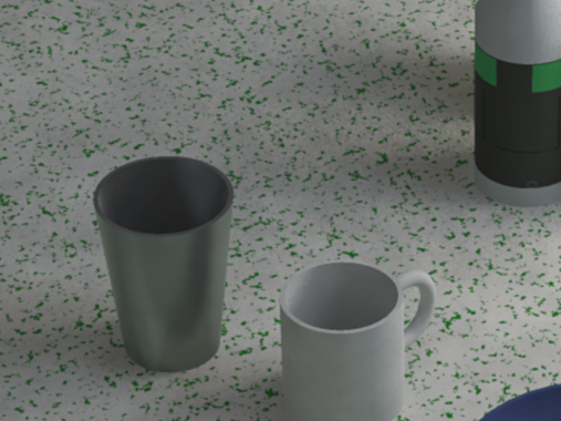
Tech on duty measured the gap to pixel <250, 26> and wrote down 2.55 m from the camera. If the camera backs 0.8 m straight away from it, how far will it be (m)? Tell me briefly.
Going by the figure you gave, it's 3.35 m.
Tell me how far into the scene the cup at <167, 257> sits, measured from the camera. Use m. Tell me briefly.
2.17 m from the camera.
